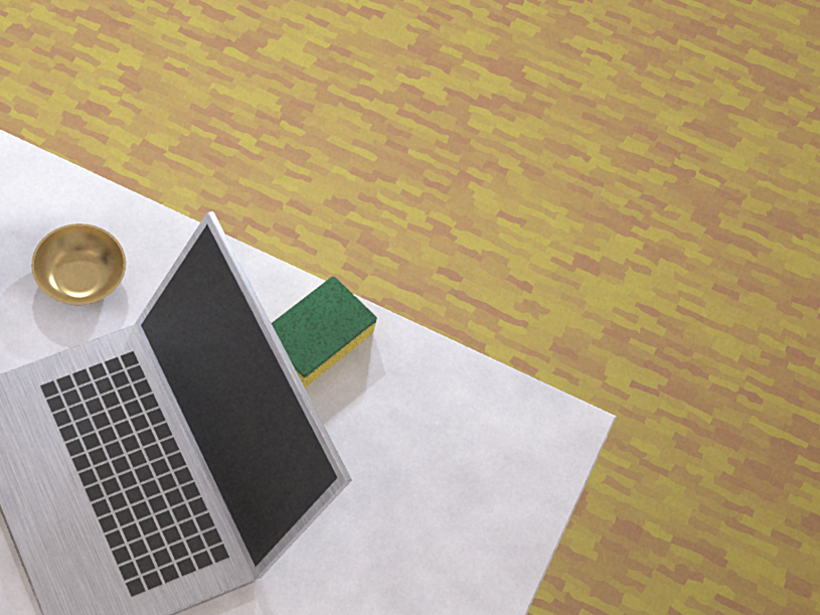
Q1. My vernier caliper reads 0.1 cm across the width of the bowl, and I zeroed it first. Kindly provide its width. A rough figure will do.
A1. It looks closer to 0.1 meters, so I'd double-check that 0.1 cm.

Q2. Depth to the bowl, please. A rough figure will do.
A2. 1.8 meters.

